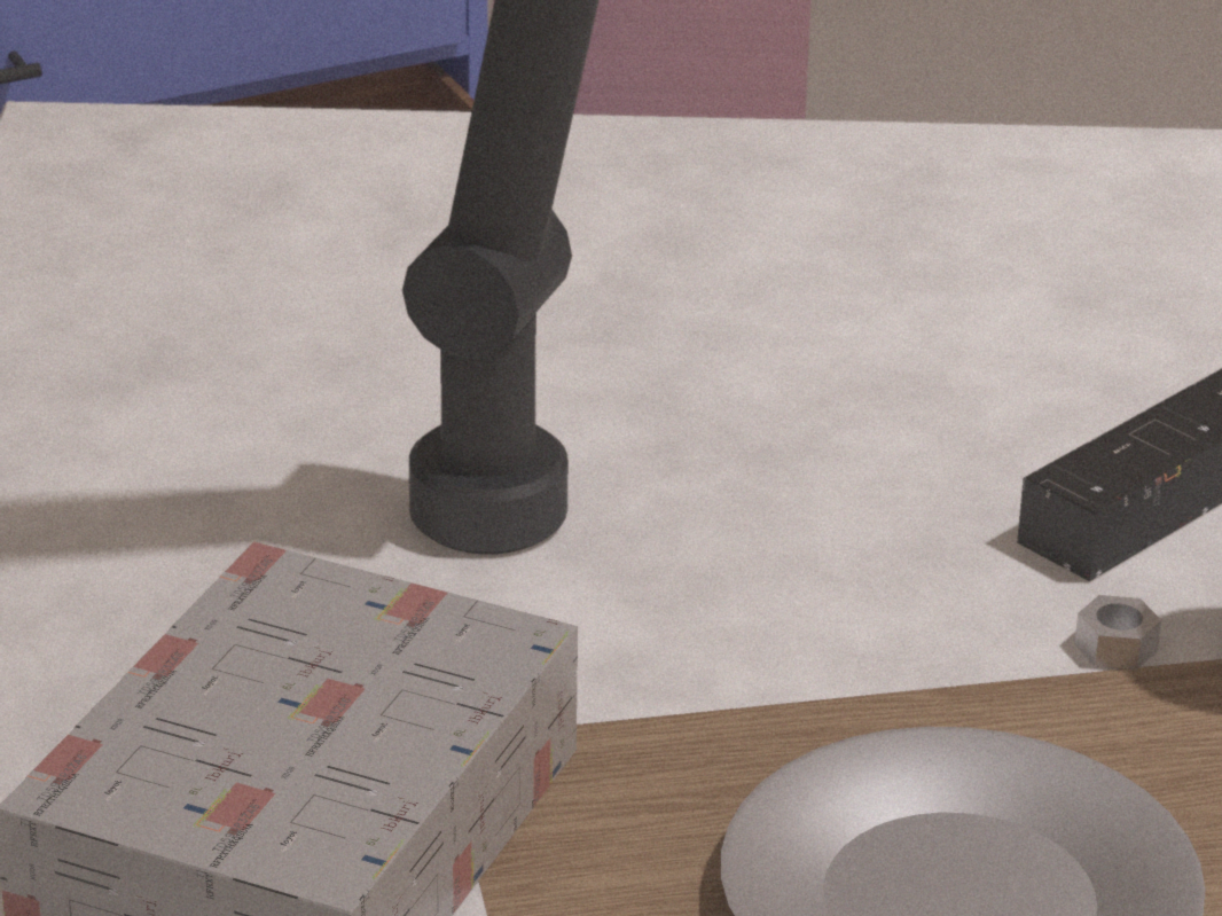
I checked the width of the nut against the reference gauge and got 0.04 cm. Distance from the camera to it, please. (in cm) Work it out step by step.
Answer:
0.04 cm can't be right, so I'll go by the picture.
Actual size ≈ 3.6 cm
Opposite edges: (1076, 629), (1159, 635)
Size in pixels = √((1159 − 1076)² + (635 − 629)²) = 83 px
Focal length ≈ 3520 px
Depth = focal length × actual size ÷ size in pixels = 3520 × 3.6 ÷ 83 = 152.7 cm
